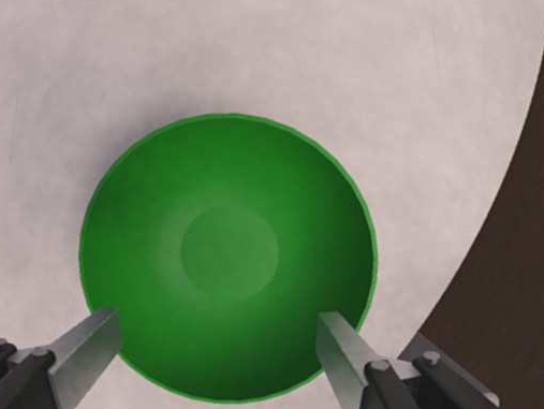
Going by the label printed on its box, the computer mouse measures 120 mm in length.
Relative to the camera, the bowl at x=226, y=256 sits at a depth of 232 mm.
